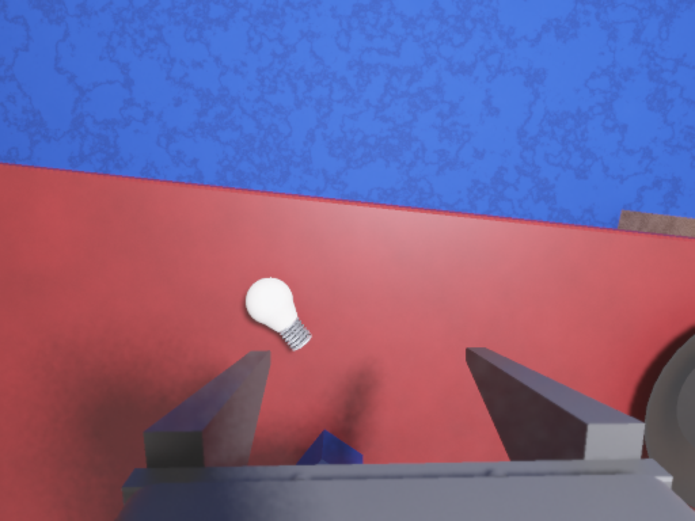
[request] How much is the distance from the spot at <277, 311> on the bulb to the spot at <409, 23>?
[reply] The direct distance between the spot at <277, 311> on the bulb and the spot at <409, 23> works out to 78 cm.
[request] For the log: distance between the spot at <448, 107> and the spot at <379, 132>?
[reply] The vector from the spot at <448, 107> to the spot at <379, 132> has a length of 15 cm.
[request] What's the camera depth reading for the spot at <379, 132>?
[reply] The depth of the spot at <379, 132> is 90 cm.
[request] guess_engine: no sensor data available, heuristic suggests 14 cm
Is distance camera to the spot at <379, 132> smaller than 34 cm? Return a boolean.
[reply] False
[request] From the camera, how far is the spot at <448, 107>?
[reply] The distance between the lens and the spot at <448, 107> is 89 cm.
